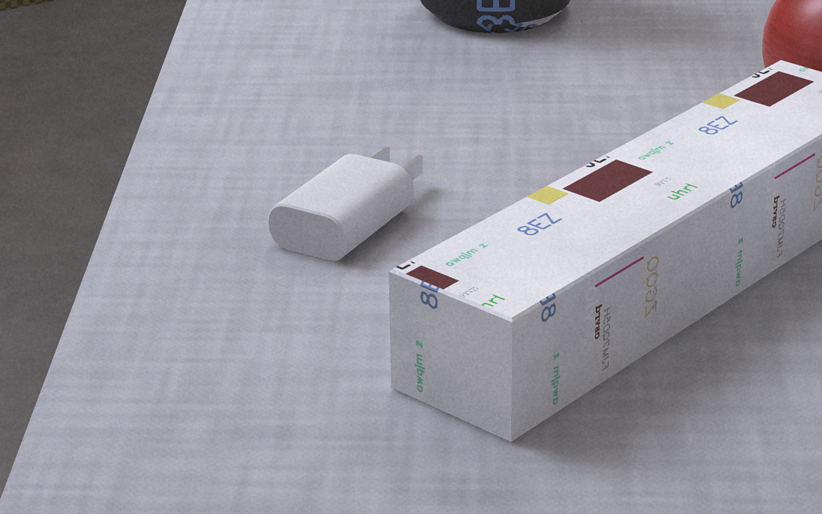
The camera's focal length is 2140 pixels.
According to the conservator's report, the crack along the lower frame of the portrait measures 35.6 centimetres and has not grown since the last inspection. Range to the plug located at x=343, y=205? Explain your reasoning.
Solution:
Real size: about 4.8 cm
Edge pixels: (284, 248), (399, 166)
Apparent size = sqrt((399 - 284)^2 + (248 - 166)^2) = 141 px
Distance from the camera = focal length * real size / apparent size = 2140 * 4.8 / 141 = 72.9 cm
